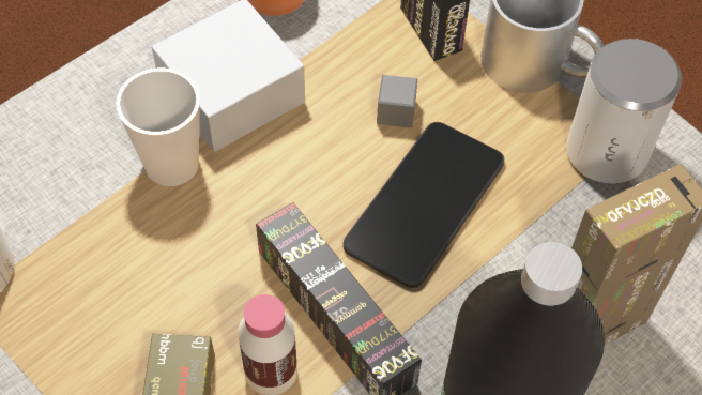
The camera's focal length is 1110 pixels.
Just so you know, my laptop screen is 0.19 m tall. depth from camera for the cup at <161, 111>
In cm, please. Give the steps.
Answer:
Physical size ≈ 9.8 cm
Edge pixels: (158, 69), (158, 183)
Apparent size = 183 - 69 = 114 px
Depth = focal length · physical size / apparent size = 1110 · 9.8 / 114 = 95.4 cm
